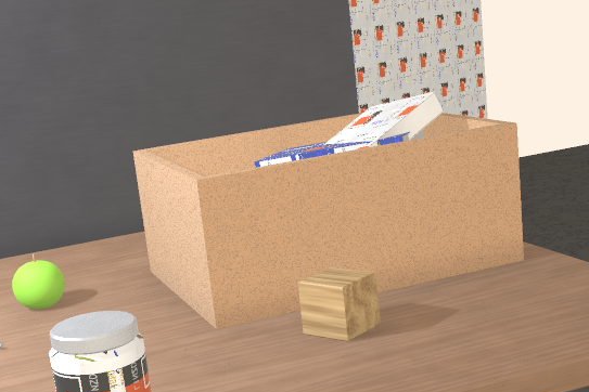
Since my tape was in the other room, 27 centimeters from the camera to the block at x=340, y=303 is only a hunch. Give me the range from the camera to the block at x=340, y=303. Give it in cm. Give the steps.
True span ≈ 8.1 cm
Edge pixels: (301, 307), (378, 300)
Span in pixels = √((378 - 301)² + (307 - 300)²) = 77 px
Focal length ≈ 1020 px
Distance from the camera = focal length · true span / span in pixels = 1020 · 8.1 / 77 = 107.3 cm
